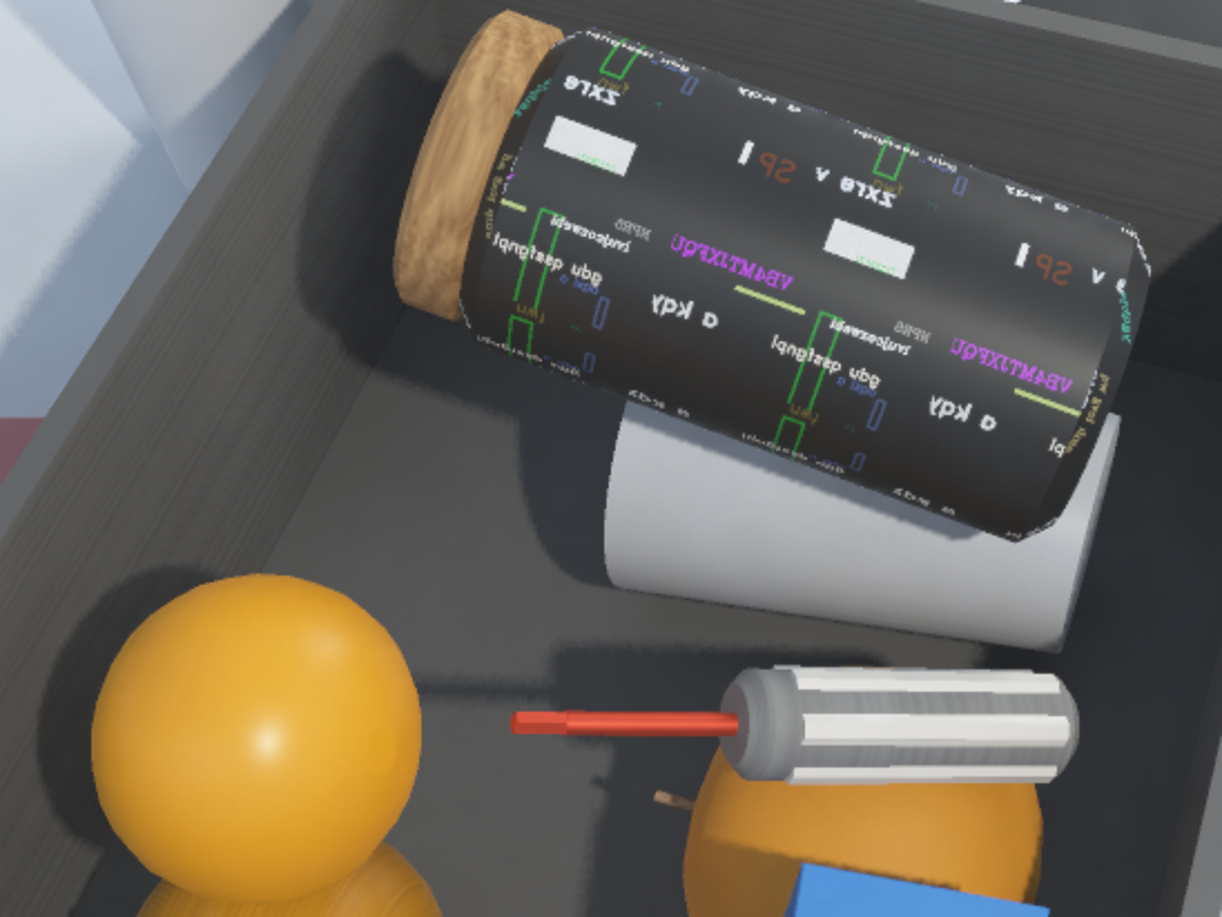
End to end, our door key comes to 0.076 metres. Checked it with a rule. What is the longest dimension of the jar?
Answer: approximately 0.151 metres
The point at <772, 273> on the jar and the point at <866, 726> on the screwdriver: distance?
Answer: approximately 0.093 metres
